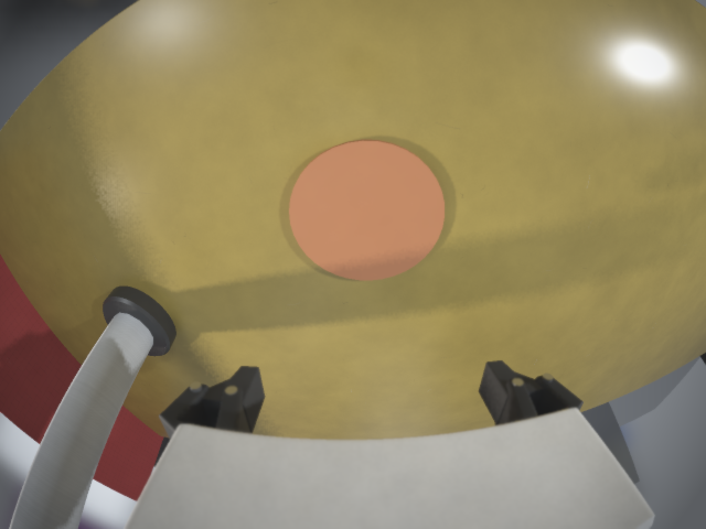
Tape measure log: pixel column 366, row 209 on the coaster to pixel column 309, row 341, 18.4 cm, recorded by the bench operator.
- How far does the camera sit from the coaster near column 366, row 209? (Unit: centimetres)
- About 24.6 cm
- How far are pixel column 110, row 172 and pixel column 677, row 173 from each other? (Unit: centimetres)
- About 62.9 cm
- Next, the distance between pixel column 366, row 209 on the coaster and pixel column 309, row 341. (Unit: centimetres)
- 18.4 cm
